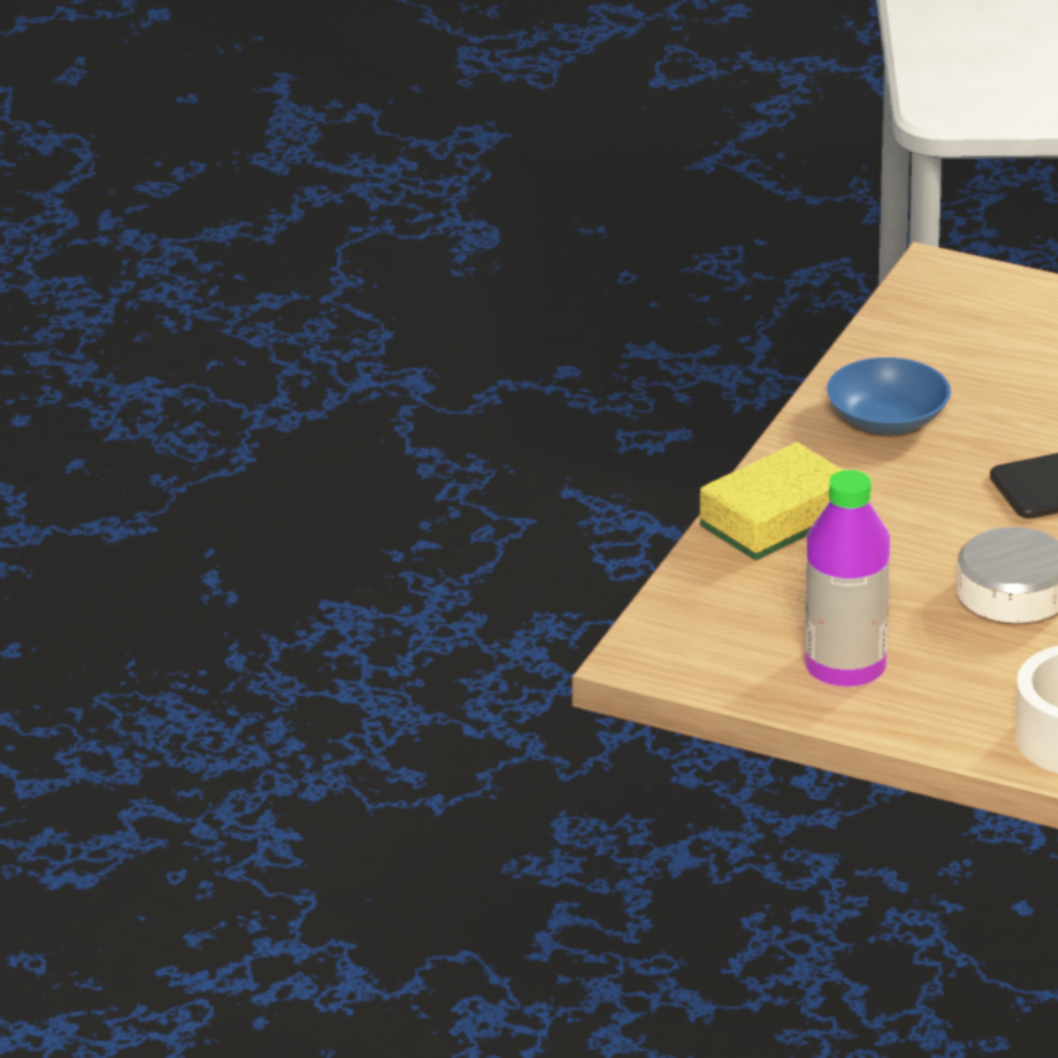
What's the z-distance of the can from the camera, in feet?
13 ft
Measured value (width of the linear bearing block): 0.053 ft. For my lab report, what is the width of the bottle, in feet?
0.2 ft
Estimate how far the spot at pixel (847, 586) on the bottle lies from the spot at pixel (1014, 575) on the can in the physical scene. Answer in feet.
0.5 ft
